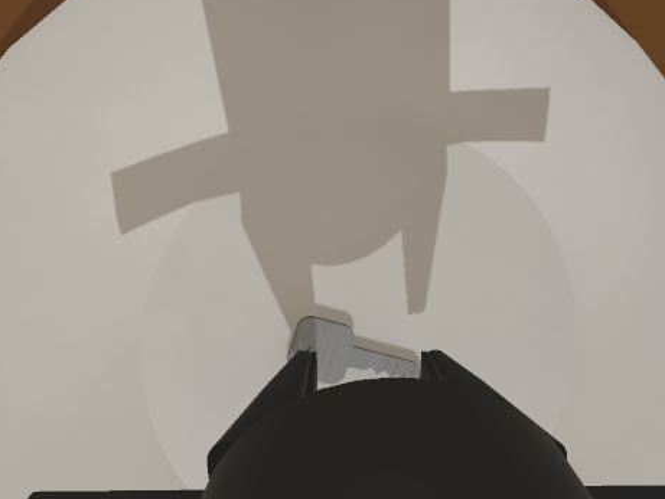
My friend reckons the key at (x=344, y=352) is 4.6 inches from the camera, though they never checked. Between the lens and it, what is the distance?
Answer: 4.9 inches from the camera.
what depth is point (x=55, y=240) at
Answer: Its depth is about 4.2 inches.
